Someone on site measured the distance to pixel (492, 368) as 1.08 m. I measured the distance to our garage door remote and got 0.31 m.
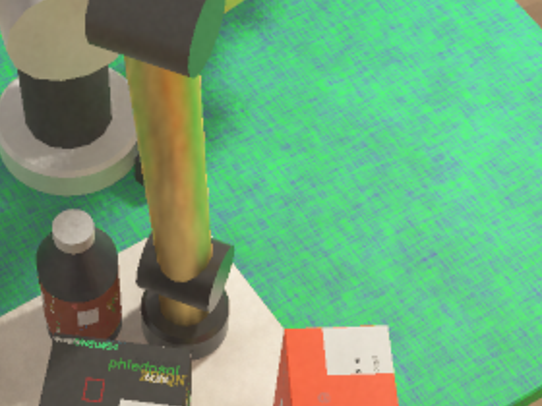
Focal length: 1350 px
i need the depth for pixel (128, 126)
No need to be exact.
1.15 m
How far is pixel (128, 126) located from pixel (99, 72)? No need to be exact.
0.08 m
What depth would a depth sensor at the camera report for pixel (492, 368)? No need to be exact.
1.08 m
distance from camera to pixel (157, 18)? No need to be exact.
0.69 m
